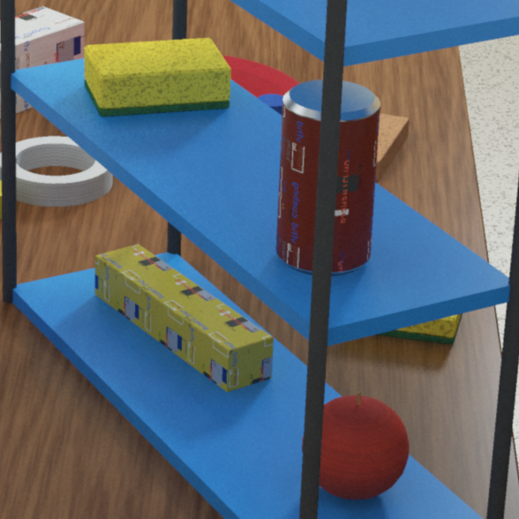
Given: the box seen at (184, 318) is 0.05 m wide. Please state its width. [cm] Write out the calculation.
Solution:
Physical size ≈ 5.0 cm (from the question)
There's nothing to calculate: the width is 5.0 cm.
